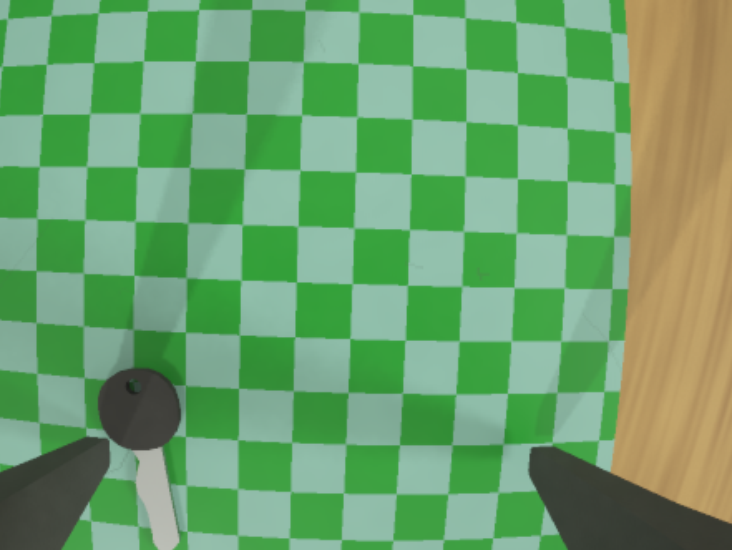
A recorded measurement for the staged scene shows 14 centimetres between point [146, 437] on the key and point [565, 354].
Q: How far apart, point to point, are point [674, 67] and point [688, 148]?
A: Roughly 2.9 centimetres.
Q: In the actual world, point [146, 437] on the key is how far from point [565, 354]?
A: 14 centimetres.
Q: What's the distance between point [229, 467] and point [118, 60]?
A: Roughly 13.9 centimetres.
